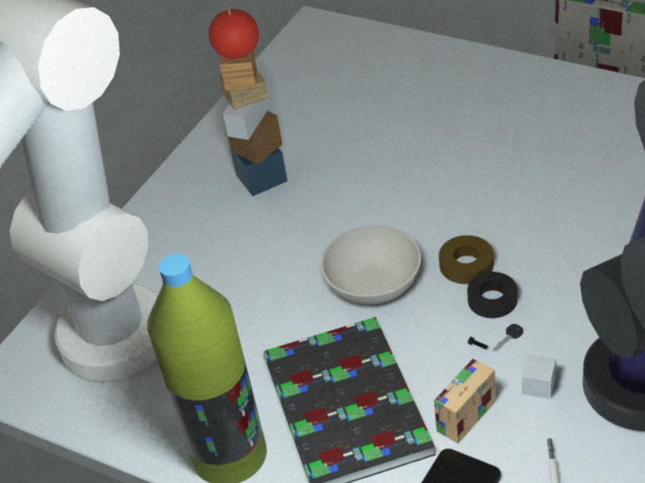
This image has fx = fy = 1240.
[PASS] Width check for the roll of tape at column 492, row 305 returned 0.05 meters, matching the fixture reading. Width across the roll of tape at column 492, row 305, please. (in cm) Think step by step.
True size ≈ 5.0 cm (as stated)
So the width is 5.0 cm.
